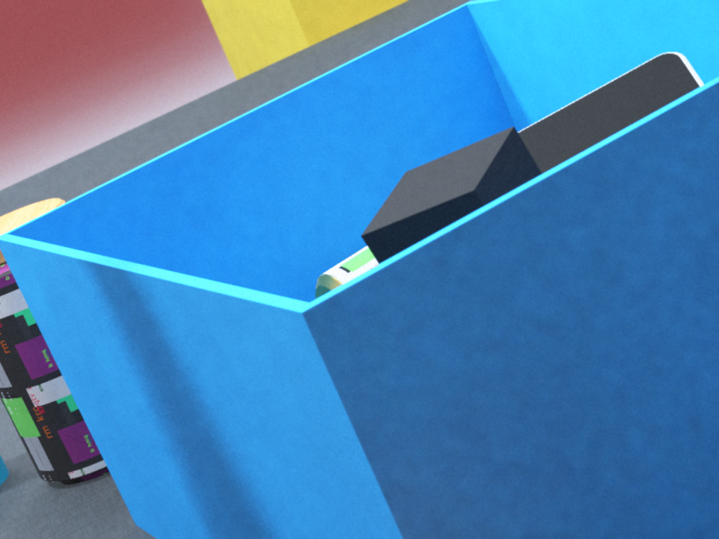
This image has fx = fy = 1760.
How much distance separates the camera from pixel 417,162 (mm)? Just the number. 981
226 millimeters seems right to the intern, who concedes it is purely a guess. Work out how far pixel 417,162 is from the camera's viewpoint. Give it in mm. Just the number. 981
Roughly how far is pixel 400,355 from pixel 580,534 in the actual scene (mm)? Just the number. 91
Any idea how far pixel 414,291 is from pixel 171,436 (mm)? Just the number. 247
